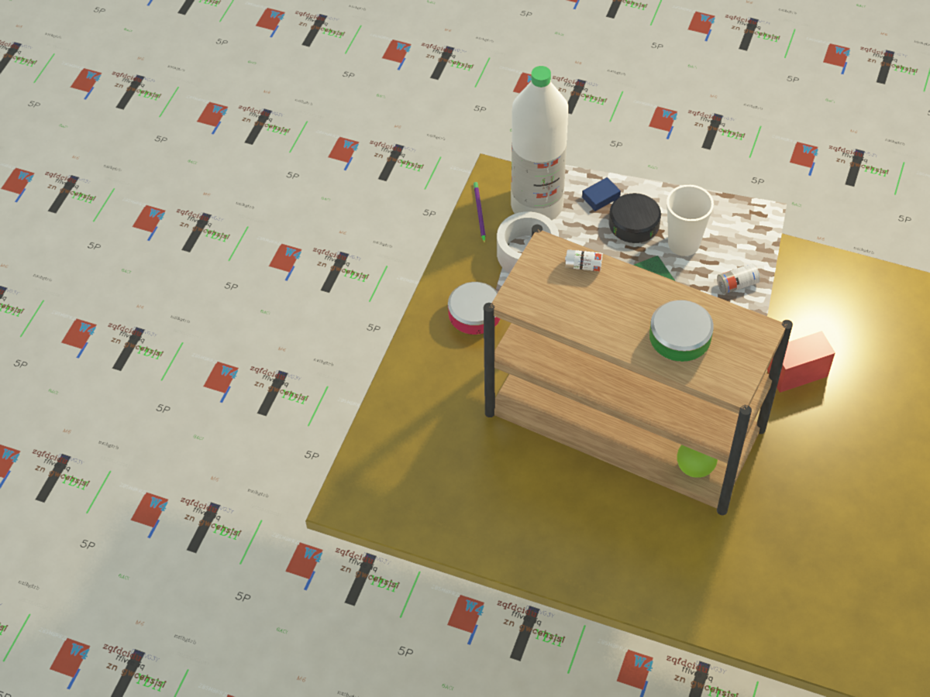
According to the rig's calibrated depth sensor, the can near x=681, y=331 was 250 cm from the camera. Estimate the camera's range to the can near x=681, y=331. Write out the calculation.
Depth ≈ 250.0 cm, as given
Answer: 250.0 cm
